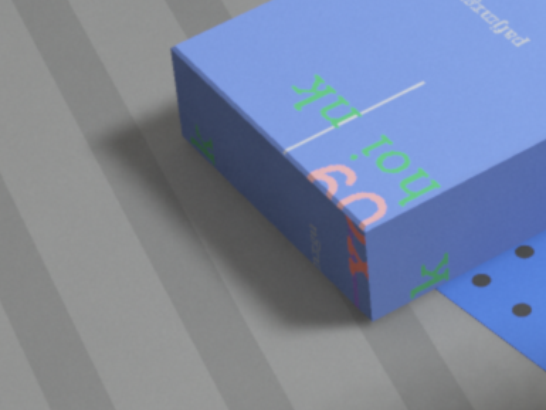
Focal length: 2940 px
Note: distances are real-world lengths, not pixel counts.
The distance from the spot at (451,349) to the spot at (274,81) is 72 mm.
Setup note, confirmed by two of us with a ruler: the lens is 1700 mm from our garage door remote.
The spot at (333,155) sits 611 mm from the camera.
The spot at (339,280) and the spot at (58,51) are 108 mm apart.
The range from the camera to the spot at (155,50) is 685 mm.
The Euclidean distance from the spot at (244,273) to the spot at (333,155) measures 35 mm.
